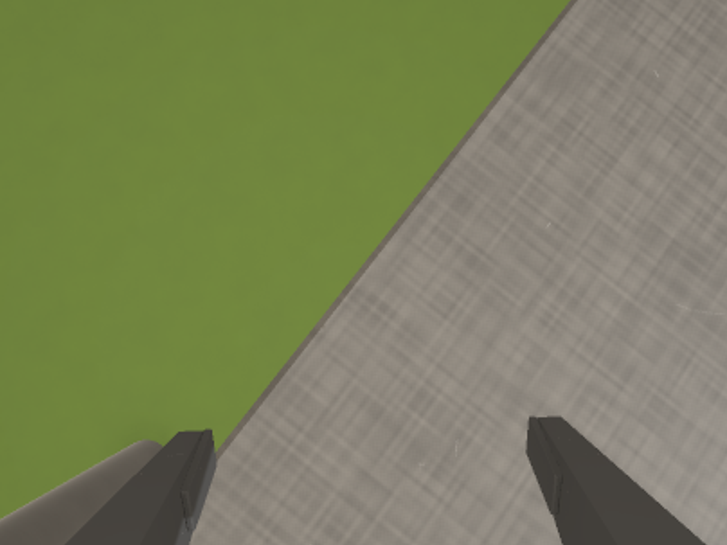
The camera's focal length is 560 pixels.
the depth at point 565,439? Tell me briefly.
It's roughly 120 mm from the lens.
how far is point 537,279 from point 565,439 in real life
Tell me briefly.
Roughly 66 mm.
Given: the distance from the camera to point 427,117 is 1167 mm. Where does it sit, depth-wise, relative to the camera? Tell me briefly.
That's given as 1167 mm.
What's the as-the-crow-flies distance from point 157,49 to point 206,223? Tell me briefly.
Straight line: 384 mm.
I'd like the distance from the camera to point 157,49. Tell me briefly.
1153 mm from the camera.
